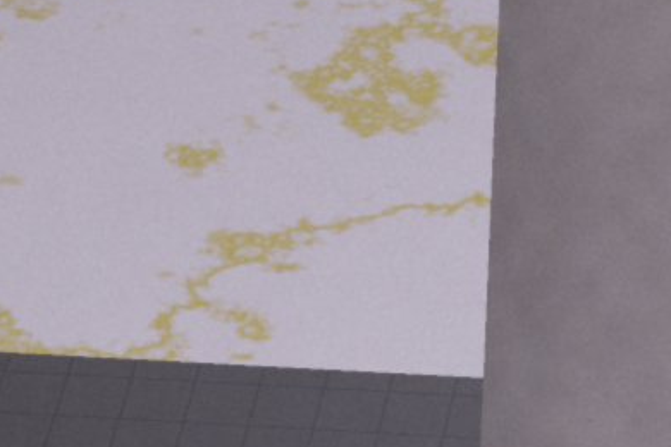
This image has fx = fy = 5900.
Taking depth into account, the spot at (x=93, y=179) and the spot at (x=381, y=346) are 8.2 inches apart.
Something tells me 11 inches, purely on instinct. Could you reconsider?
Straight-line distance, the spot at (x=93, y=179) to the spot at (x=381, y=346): 8.2 inches.
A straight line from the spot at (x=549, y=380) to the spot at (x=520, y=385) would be 0.4 inches long.
